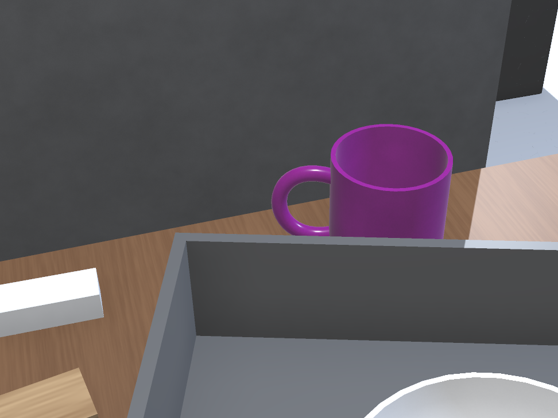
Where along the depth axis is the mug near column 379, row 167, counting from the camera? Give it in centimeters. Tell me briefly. Roughly 54.9 cm.
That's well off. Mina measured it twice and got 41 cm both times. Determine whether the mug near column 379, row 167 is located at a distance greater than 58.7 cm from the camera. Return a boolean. false
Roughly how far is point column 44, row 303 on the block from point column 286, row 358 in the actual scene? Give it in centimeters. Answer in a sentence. I get 10.9 cm.
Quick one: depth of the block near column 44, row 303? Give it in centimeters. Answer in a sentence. The depth is 37.1 cm.
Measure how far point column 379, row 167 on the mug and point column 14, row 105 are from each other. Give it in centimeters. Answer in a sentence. It comes to 34.8 cm.
